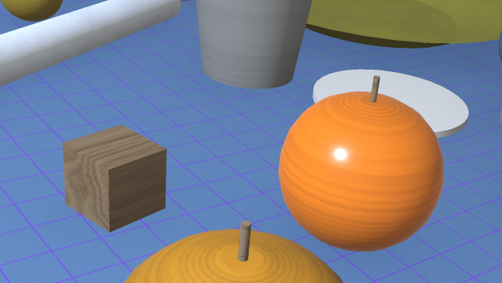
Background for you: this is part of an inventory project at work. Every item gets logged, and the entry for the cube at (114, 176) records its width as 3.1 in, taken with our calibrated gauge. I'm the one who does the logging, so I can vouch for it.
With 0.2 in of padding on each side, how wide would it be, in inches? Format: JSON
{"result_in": 3.5}

